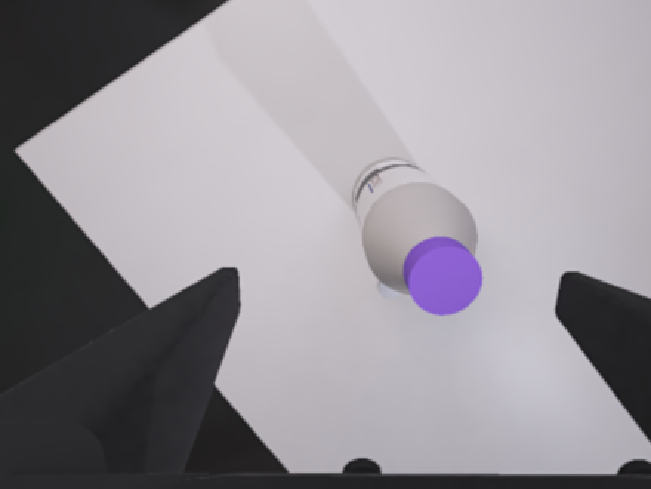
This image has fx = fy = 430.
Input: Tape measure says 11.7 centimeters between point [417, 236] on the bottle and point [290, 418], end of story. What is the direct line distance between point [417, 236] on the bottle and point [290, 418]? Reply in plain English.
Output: Straight line: 11.7 centimeters.
